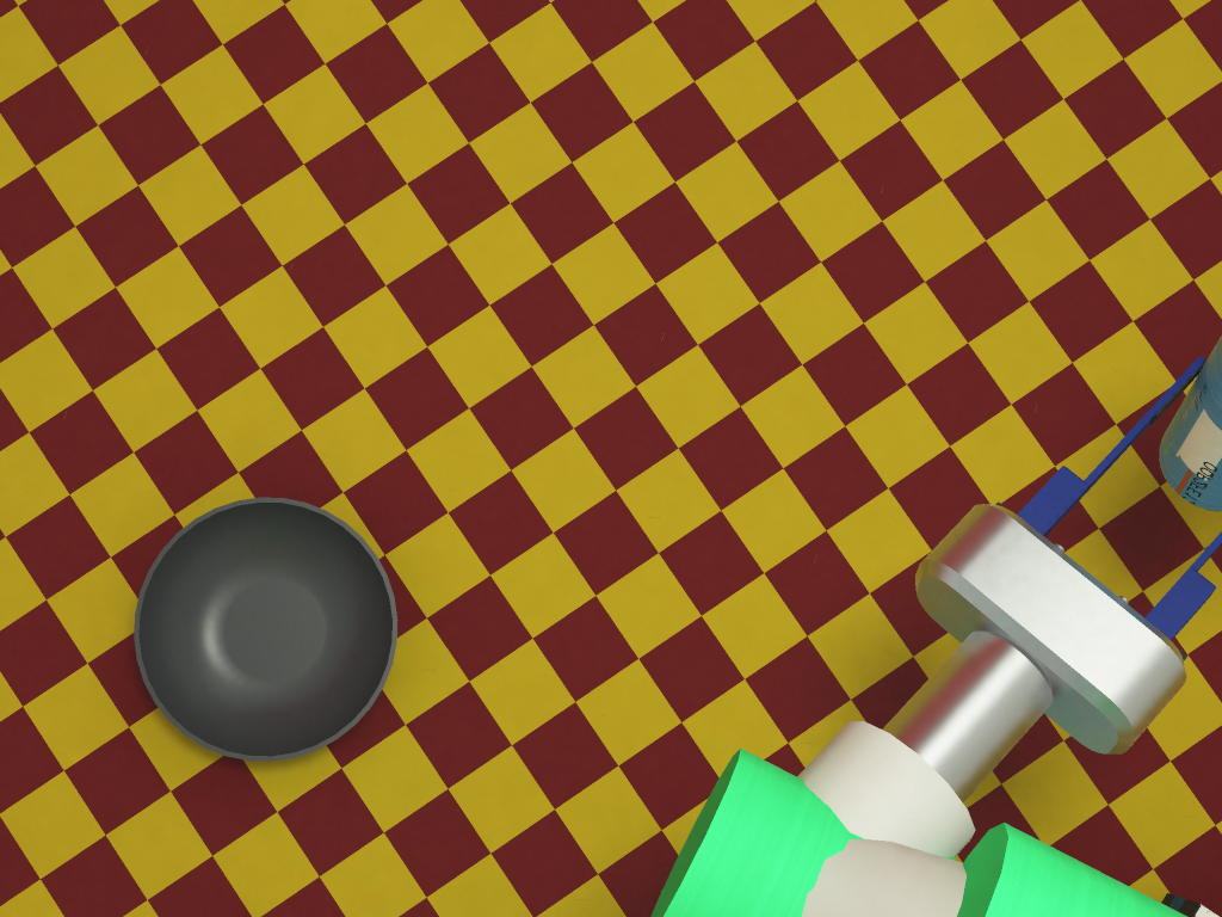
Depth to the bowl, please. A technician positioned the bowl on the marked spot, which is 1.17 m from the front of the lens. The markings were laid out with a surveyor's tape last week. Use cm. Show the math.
Distance from the camera ≈ 117.0 cm (your figure)
Answer: 117.0 cm
